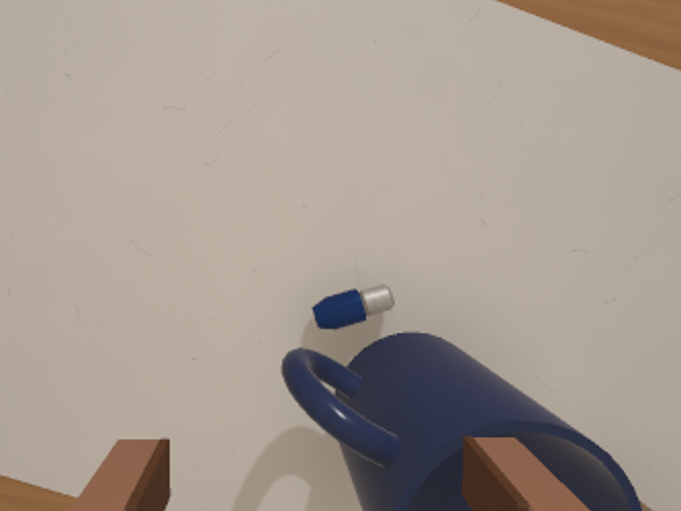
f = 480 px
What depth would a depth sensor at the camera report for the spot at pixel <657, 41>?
23.7 cm
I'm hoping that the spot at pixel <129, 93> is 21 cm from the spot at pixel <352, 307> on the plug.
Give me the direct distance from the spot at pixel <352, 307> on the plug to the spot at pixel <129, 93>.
13.4 cm
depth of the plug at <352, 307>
20.8 cm
